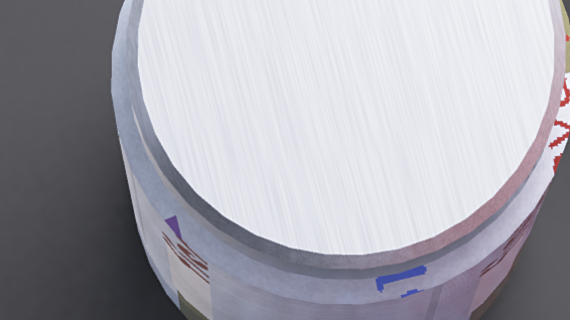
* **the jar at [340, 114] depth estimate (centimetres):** 60.4
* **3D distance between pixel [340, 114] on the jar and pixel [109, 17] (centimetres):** 14.1
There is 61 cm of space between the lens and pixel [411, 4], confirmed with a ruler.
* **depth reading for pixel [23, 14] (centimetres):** 74
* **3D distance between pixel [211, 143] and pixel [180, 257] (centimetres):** 4.4
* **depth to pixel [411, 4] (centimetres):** 61
